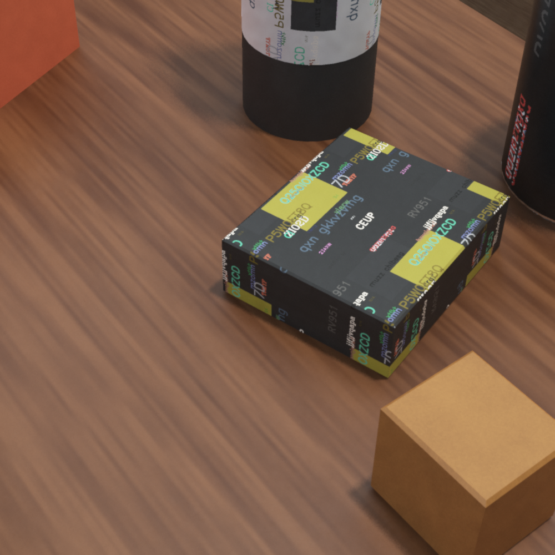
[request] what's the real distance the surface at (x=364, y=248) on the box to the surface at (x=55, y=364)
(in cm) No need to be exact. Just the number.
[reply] 12
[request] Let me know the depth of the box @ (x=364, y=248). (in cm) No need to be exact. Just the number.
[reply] 39
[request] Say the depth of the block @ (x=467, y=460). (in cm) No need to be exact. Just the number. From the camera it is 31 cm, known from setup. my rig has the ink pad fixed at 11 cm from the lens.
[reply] 31
